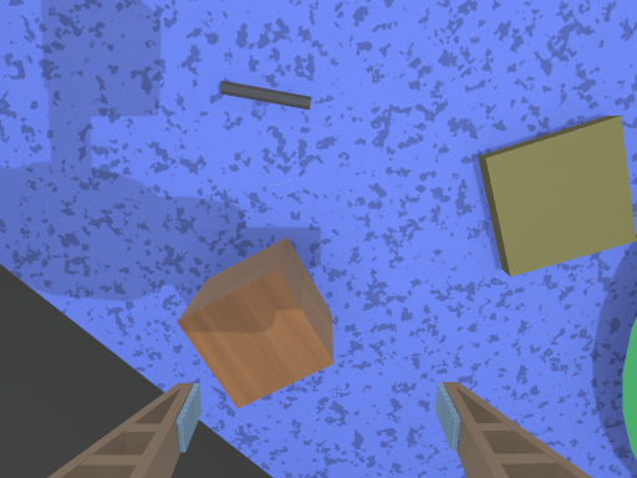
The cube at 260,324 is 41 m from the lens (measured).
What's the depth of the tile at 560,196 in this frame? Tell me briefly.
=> It's 0.187 m away.
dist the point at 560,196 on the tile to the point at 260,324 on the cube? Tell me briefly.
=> Close to 0.141 m.
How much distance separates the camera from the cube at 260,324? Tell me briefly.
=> 41 m can't be right. It looks like about 0.166 m.
